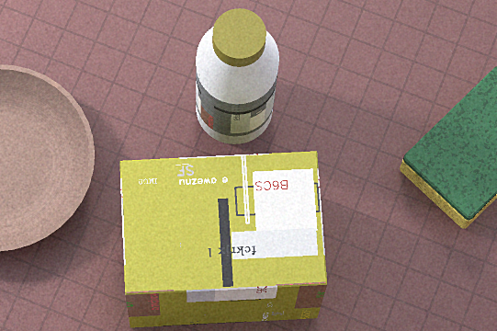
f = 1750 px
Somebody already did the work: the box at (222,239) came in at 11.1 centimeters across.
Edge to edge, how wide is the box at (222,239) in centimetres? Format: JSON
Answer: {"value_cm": 11.1}
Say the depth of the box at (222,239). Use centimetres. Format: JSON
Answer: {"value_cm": 97.2}
